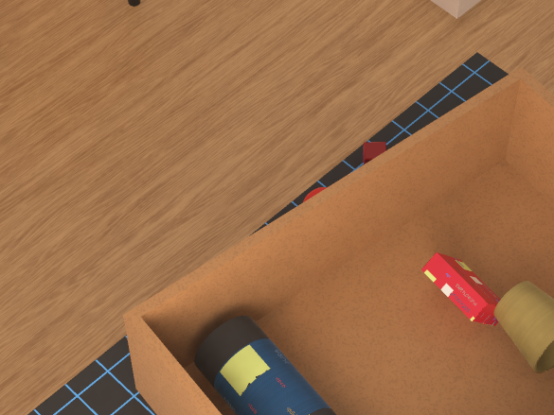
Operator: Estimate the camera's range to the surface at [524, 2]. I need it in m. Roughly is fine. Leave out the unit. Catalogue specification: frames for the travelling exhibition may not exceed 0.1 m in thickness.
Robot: 3.4
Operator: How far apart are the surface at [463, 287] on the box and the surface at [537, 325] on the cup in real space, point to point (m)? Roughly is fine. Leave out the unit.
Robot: 0.1
